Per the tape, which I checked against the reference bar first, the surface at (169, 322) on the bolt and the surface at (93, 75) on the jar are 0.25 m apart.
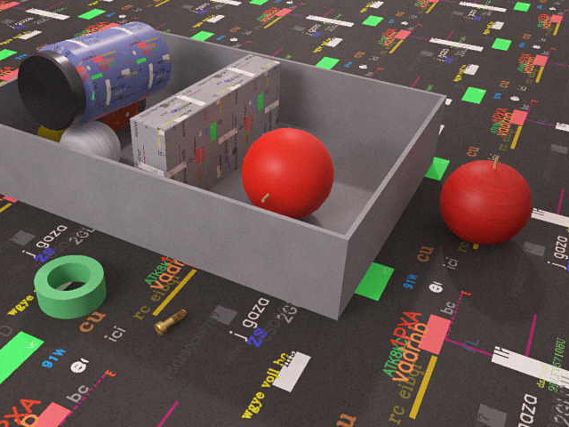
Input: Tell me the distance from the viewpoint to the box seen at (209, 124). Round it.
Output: ~0.64 m
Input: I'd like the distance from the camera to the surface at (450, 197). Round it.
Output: ~0.61 m
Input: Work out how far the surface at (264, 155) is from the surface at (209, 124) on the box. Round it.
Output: ~0.08 m
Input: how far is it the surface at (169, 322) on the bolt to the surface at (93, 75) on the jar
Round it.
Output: 0.25 m
